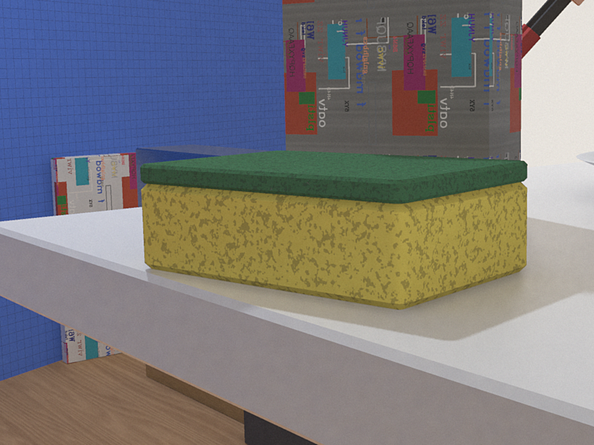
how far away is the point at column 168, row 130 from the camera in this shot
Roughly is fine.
Around 395 centimetres
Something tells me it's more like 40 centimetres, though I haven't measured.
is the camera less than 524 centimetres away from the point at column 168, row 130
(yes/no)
Yes
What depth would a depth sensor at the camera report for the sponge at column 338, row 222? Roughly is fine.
Around 25 centimetres
